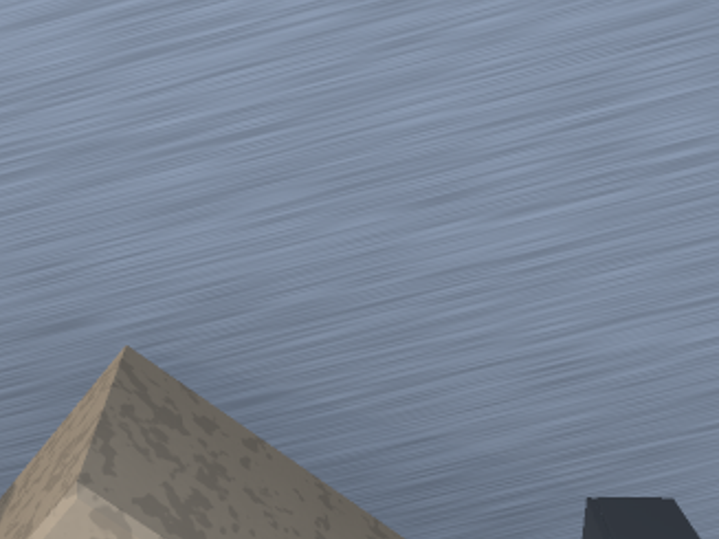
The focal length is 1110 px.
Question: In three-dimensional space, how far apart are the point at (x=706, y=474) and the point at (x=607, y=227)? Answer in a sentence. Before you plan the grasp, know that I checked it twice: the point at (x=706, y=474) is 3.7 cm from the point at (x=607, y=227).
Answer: A straight line from the point at (x=706, y=474) to the point at (x=607, y=227) would be 3.7 cm long.

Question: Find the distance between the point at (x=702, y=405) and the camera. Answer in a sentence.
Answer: The camera sees the point at (x=702, y=405) at a depth of 14.2 cm.

